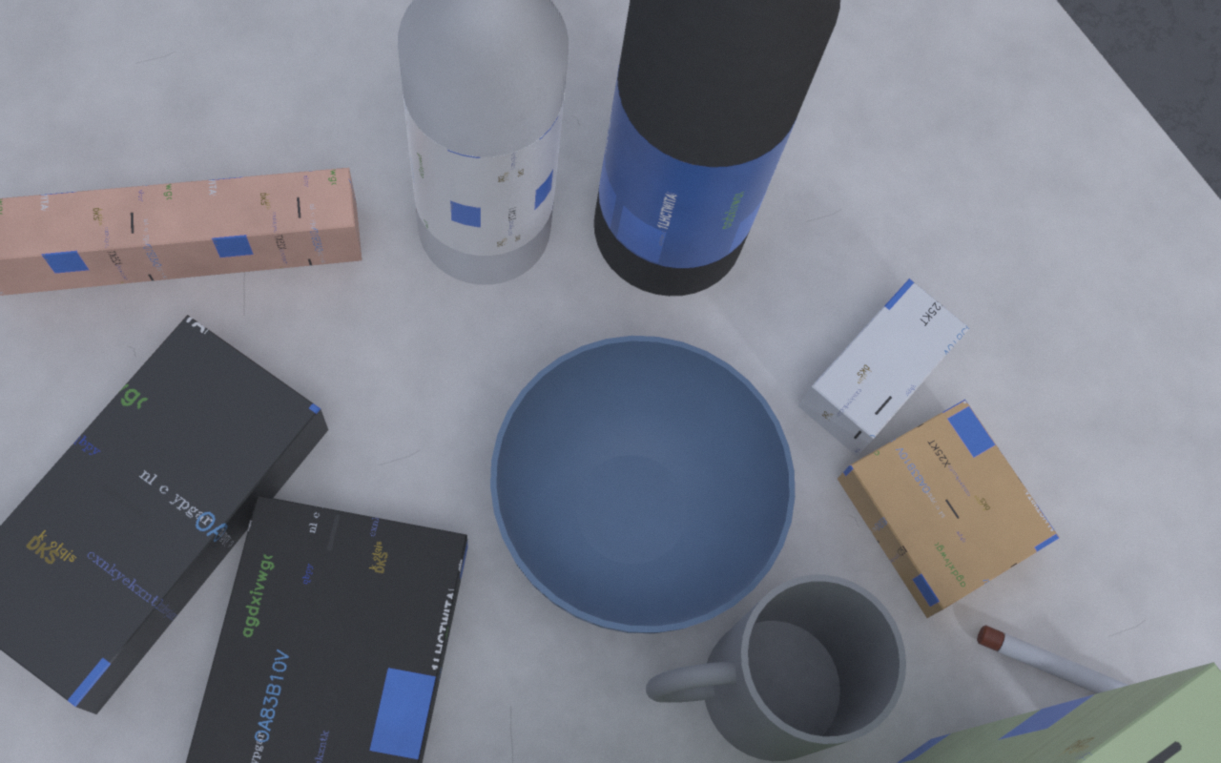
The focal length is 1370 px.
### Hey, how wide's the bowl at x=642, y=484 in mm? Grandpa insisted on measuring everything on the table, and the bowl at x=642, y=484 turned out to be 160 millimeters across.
The answer is 160 millimeters.

